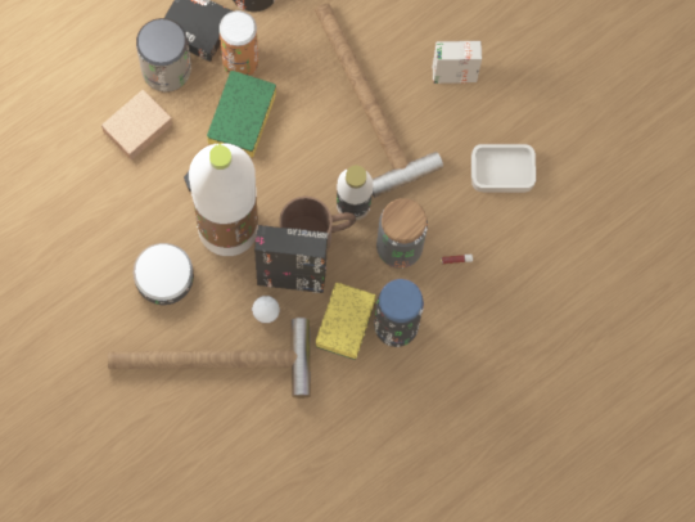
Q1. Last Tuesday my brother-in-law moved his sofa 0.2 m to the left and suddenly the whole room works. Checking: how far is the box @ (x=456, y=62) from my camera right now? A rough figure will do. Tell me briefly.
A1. Close to 2.8 m.

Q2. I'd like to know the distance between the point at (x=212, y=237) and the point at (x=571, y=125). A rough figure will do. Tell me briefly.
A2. Roughly 0.6 m.

